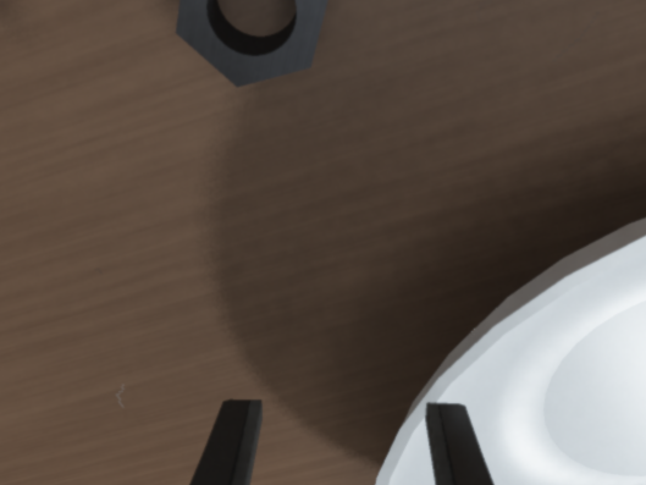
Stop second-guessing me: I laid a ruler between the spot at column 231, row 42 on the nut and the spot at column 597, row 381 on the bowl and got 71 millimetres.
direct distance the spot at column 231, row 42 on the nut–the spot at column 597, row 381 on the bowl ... 71 millimetres
